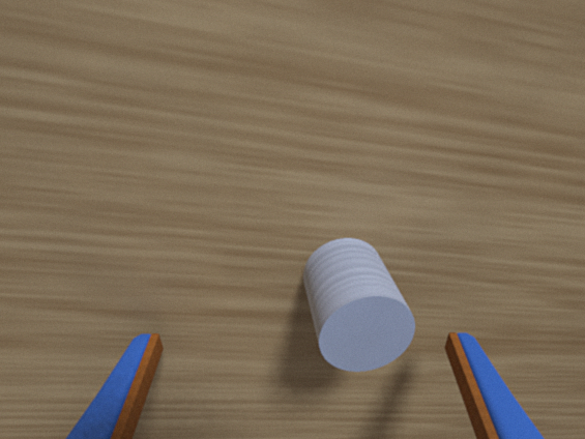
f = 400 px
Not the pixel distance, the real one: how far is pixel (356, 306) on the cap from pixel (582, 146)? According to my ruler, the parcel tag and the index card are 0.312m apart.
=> Roughly 0.074m in a straight line.
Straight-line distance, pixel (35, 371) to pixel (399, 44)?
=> 0.128m
